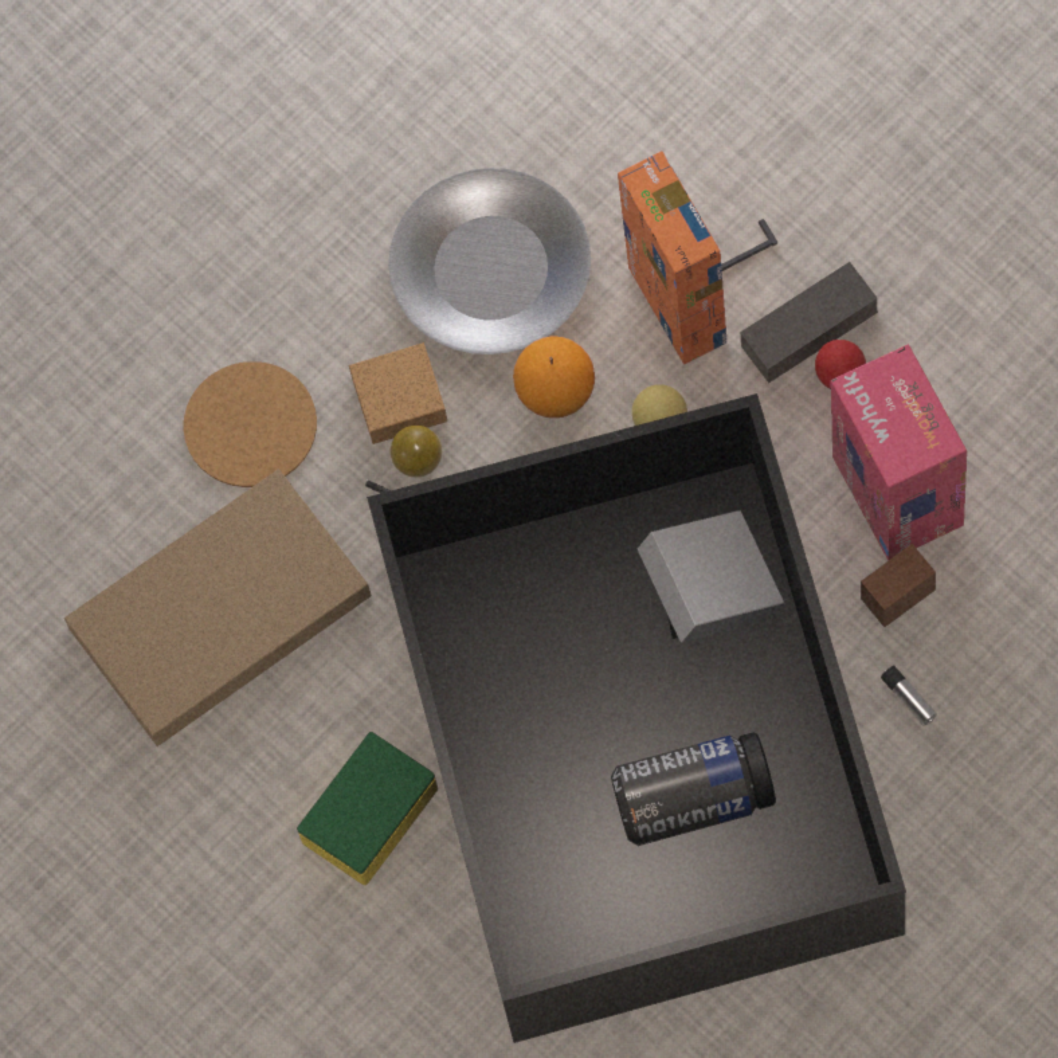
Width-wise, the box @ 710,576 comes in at 9 centimeters.
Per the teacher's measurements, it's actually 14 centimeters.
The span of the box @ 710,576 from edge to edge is 14 centimeters.
